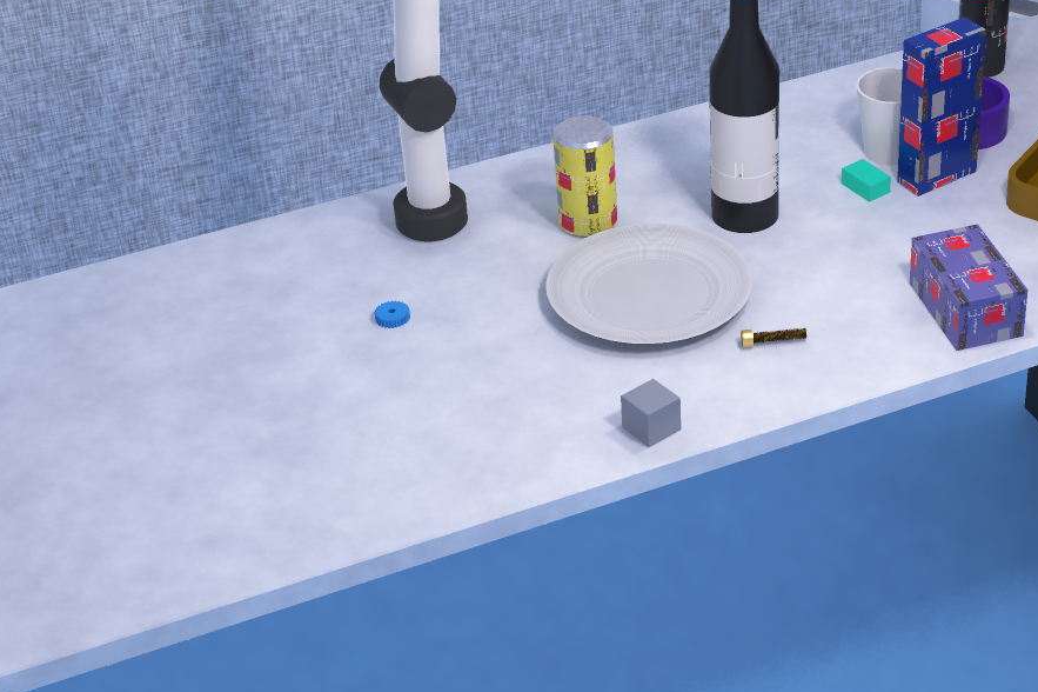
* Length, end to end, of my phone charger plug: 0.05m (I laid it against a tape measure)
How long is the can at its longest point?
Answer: Maybe 0.13m.
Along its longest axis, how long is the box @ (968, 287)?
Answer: I'd say 0.14m.
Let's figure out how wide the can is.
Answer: Something like 0.06m.
